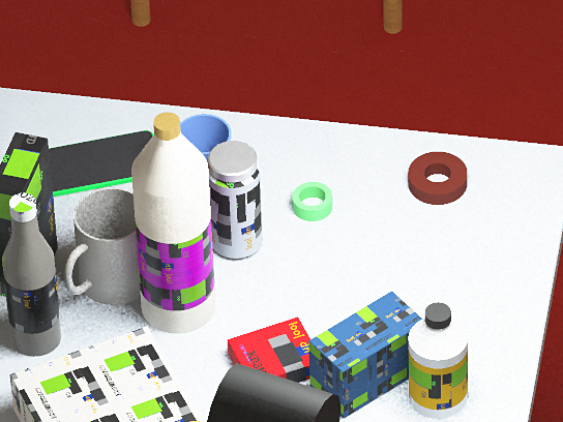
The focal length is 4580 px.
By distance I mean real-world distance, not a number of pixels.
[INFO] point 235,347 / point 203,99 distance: 150 centimetres.
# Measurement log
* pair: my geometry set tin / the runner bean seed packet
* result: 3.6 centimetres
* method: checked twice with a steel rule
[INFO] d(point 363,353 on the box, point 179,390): 21 centimetres.
